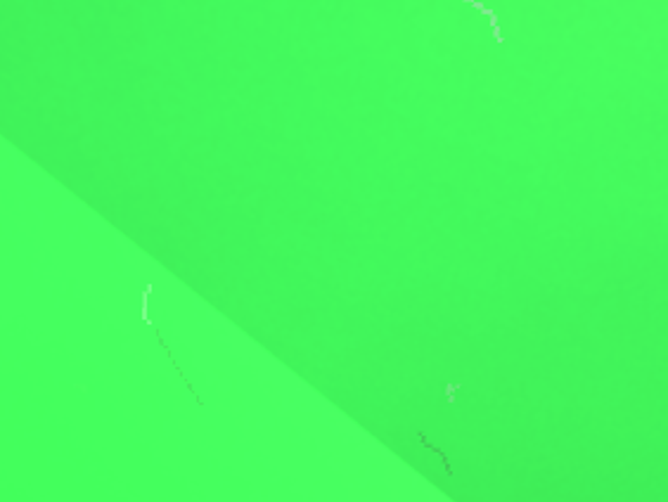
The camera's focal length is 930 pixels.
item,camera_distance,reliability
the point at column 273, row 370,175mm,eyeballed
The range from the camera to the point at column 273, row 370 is 89mm.
